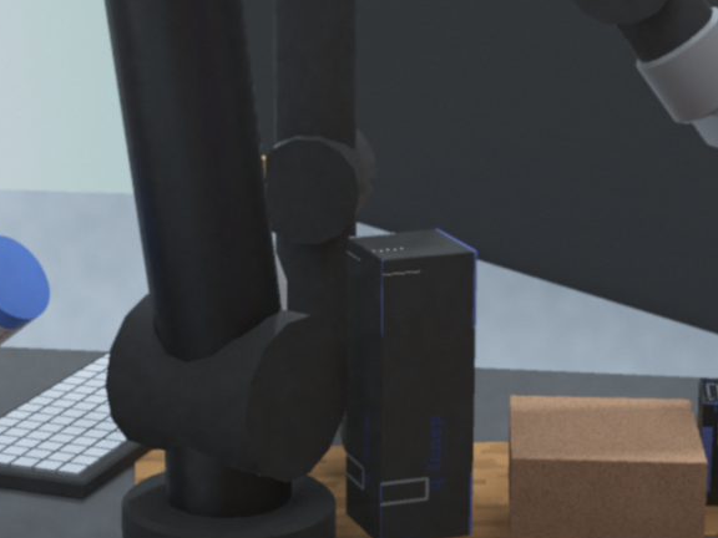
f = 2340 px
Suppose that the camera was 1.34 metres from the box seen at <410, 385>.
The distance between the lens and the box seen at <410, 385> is 1.34 metres.
